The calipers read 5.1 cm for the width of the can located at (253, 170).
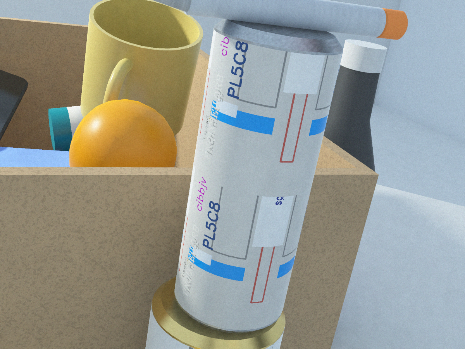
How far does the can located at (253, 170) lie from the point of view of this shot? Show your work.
True size = 5.1 cm (as stated)
Edge pixels: (192, 169), (311, 187)
Apparent size = sqrt((311 - 192)^2 + (187 - 169)^2) = 120 px
Focal length: about 600 px
Distance from the camera = focal length * true size / apparent size = 600 * 5.1 / 120 = 25.5 cm
